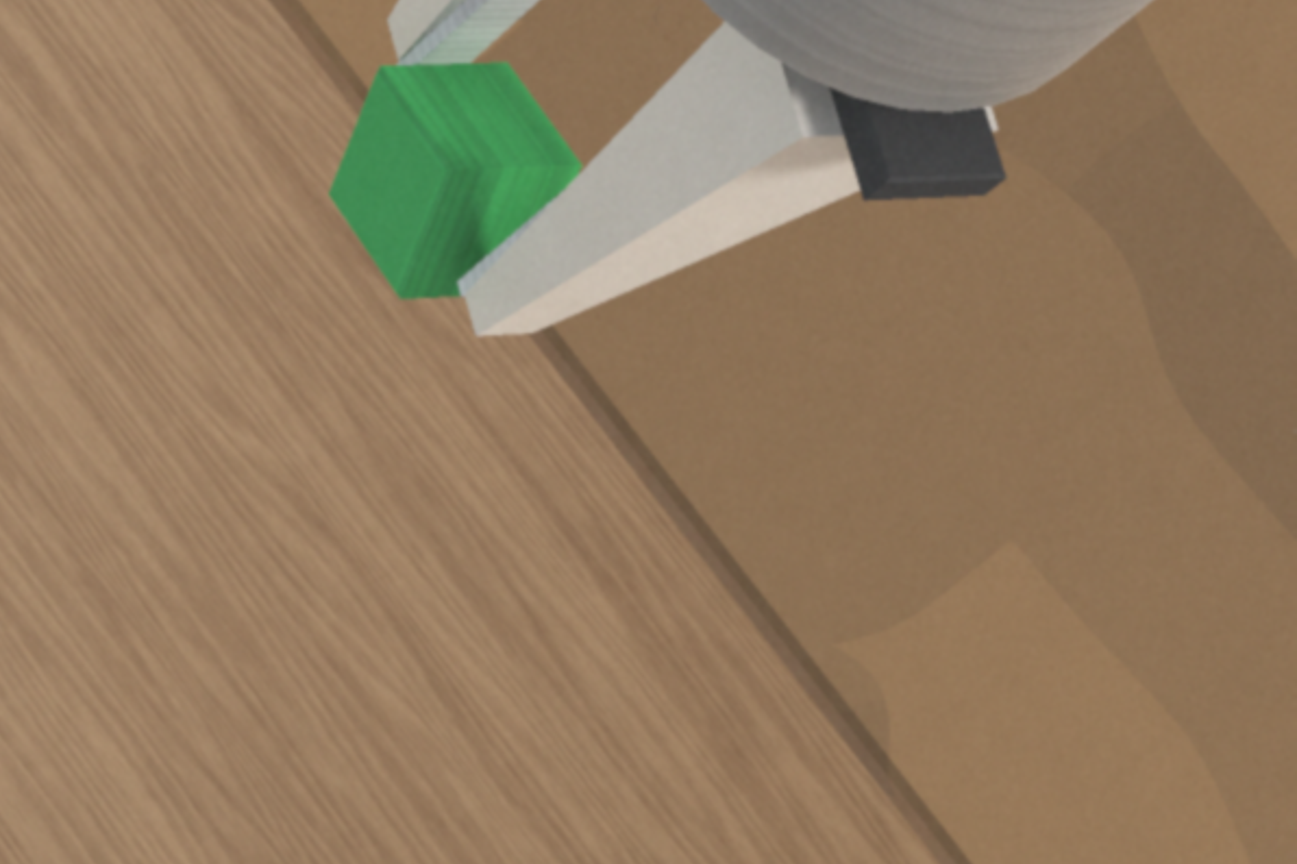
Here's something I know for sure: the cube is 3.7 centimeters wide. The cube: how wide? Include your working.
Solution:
Real span = 3.7 cm (given)
No estimate is needed, so the answer is 3.7 cm.
